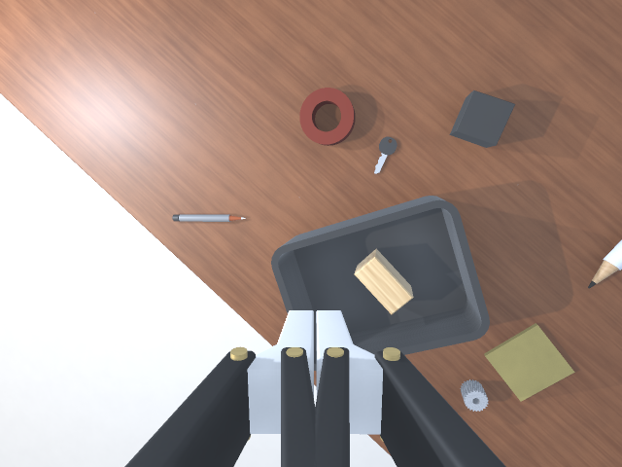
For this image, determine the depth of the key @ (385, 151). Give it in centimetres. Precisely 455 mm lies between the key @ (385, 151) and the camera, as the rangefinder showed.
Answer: 45.5 cm
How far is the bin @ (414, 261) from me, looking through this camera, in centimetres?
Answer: ~46.9 cm
